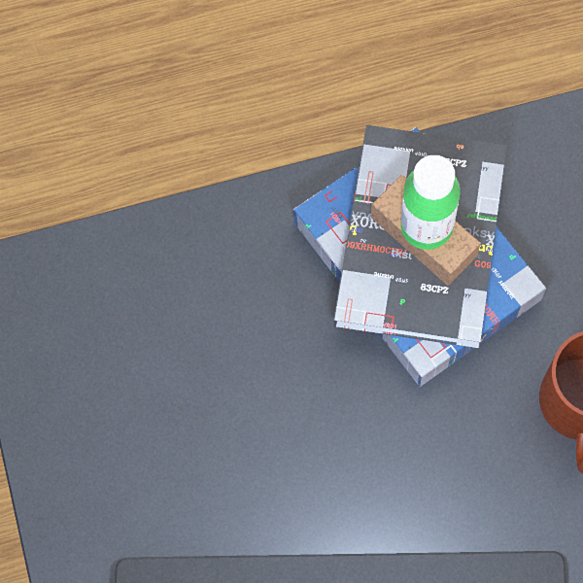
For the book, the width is 119 mm.
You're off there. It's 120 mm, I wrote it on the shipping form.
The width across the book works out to 120 mm.
